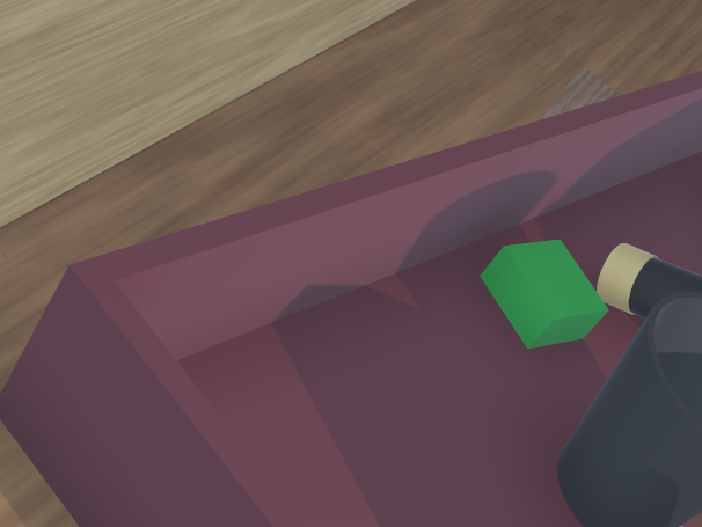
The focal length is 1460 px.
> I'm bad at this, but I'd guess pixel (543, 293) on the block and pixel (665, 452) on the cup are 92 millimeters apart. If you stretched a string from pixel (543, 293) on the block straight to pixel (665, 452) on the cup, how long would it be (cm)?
12.1 cm
